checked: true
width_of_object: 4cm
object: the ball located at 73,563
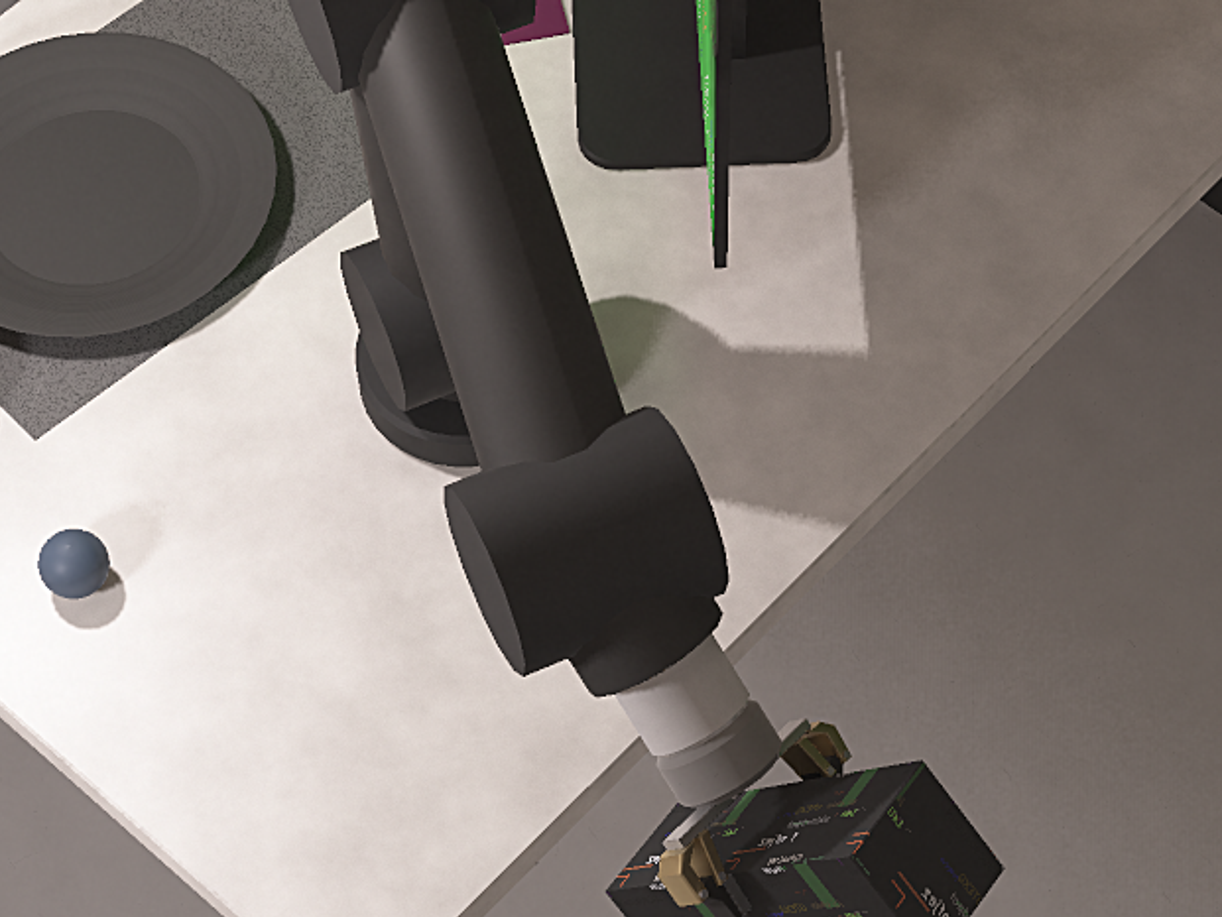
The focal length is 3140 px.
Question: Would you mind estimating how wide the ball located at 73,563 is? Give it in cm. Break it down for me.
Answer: Real span = 4.0 cm, as given
So the width is 4.0 cm.
